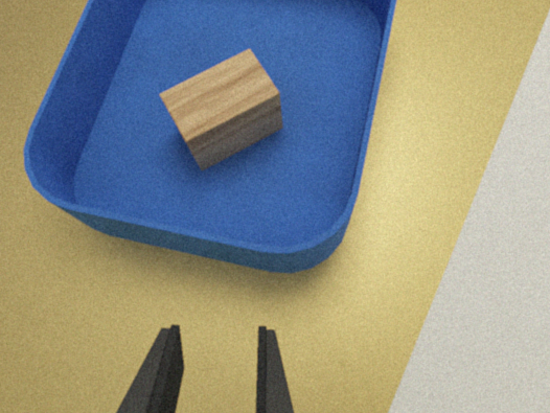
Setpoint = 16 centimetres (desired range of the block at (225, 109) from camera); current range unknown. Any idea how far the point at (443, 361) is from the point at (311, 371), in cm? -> About 6.6 centimetres, straight-line.
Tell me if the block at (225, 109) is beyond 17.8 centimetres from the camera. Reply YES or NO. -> YES
